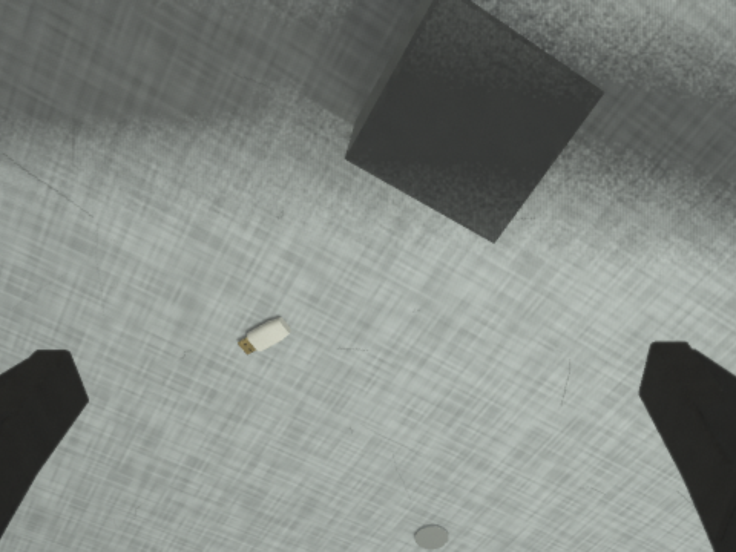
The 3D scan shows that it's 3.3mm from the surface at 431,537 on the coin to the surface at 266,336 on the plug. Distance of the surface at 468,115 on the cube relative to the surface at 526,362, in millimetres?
approx. 154mm
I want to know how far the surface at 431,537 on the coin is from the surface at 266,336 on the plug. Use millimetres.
About 171mm, going by the photo. Is 3.3mm a typo?
